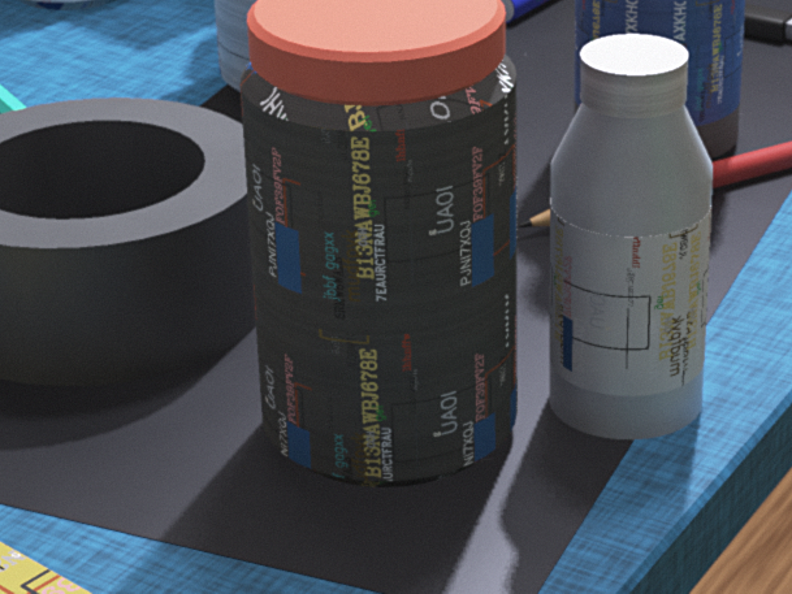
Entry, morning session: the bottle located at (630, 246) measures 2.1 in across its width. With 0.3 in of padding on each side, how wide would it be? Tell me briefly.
It works out to 2.7 in.
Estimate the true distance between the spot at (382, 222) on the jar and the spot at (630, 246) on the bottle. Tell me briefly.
3.6 in
